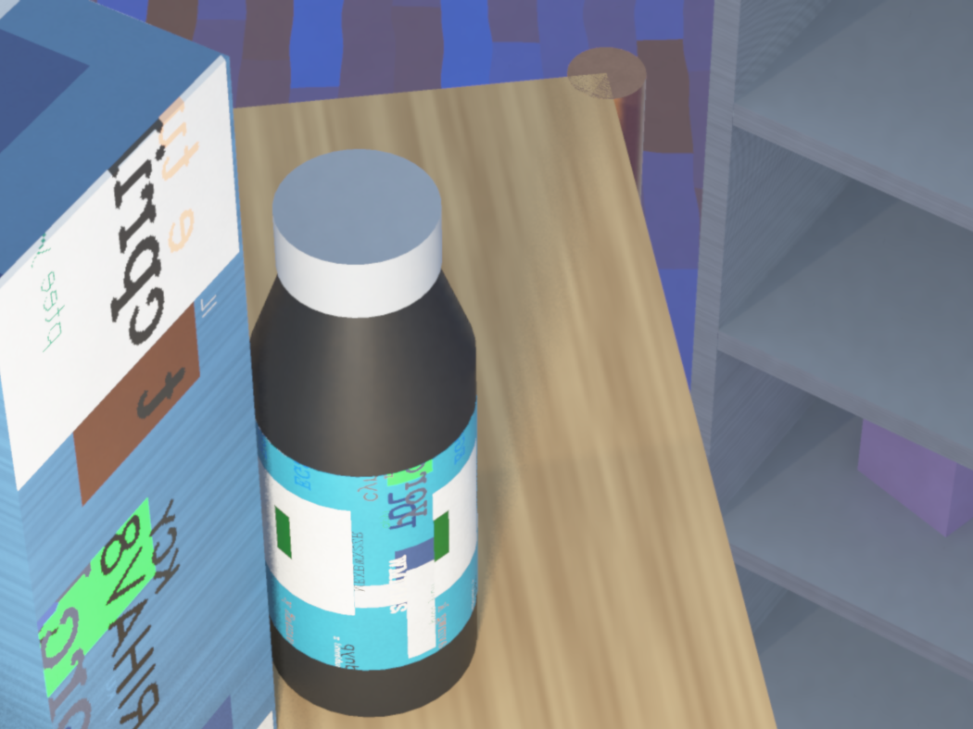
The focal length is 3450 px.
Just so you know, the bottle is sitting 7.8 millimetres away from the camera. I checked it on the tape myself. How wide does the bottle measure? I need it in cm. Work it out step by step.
7.8 millimetres can't be right, so I'll go by the picture.
Depth: about 64.2 cm
Opposite edges: (257, 440), (476, 425)
Size in the image = sqrt((476 - 257)^2 + (440 - 425)^2) = 220 px
Actual size = depth * size in the image / focal length = 64.2 * 220 / 3450 = 4.1 cm
